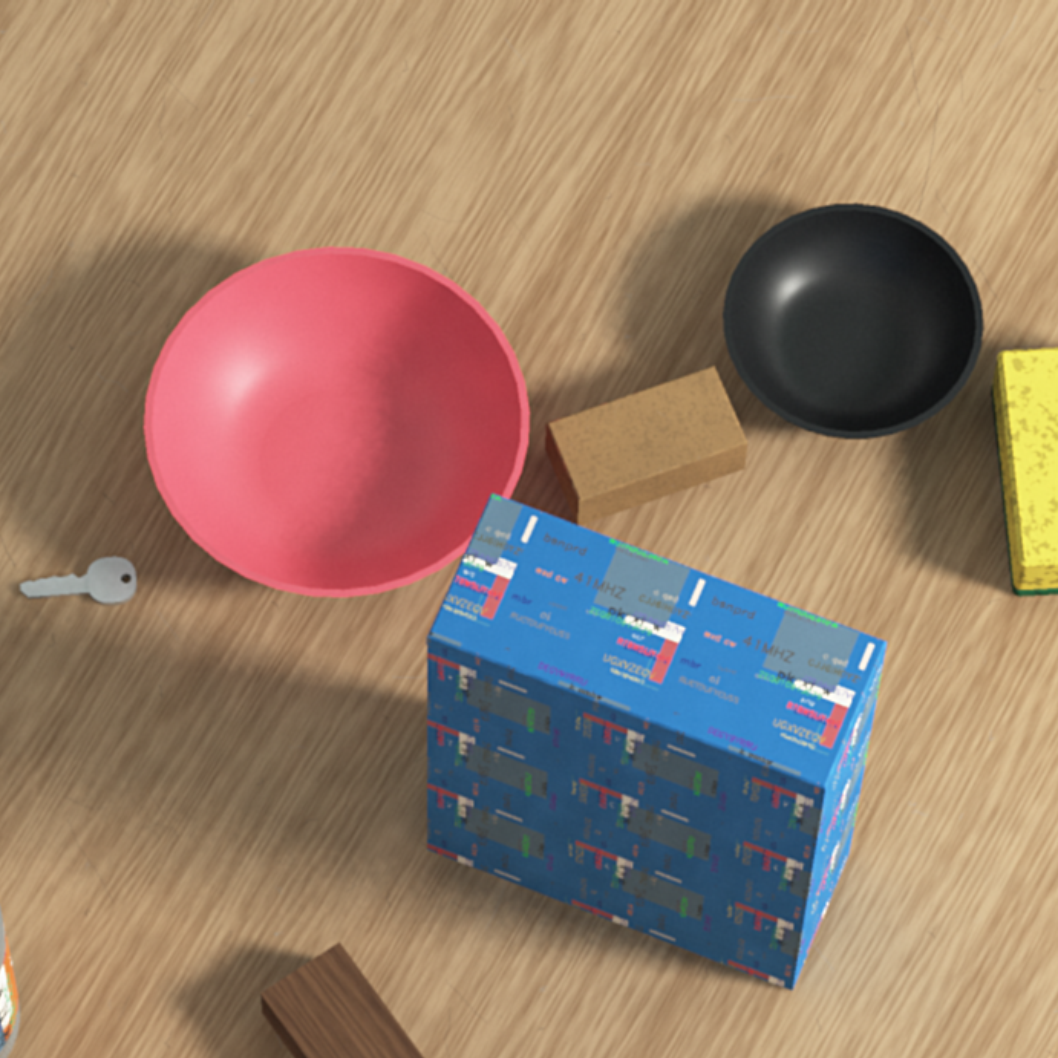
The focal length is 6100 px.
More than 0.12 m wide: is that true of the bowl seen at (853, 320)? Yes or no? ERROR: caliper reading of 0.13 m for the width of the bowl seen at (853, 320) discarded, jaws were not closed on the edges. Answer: no
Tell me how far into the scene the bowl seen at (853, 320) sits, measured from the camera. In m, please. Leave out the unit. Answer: 2.4
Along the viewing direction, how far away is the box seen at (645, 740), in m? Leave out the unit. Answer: 2.13
